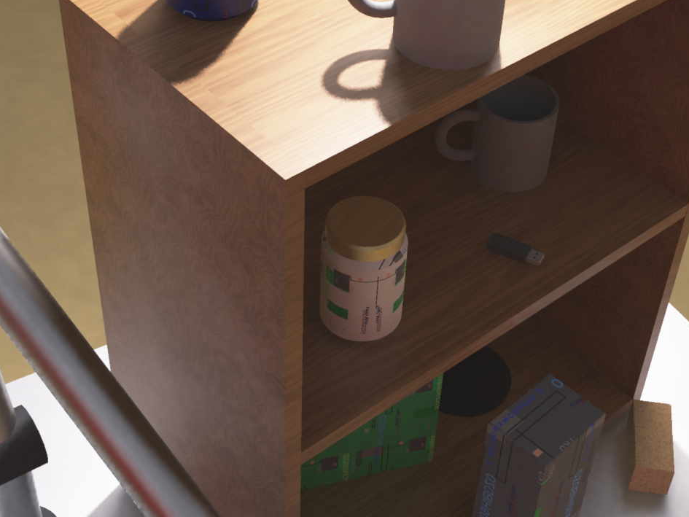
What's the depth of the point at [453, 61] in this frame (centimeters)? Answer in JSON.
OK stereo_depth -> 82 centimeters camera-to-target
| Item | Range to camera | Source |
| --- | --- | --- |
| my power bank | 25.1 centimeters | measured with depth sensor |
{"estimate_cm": 82}
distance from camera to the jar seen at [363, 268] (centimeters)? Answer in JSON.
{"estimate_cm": 95}
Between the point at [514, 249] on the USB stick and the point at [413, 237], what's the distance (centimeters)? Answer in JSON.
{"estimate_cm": 8.4}
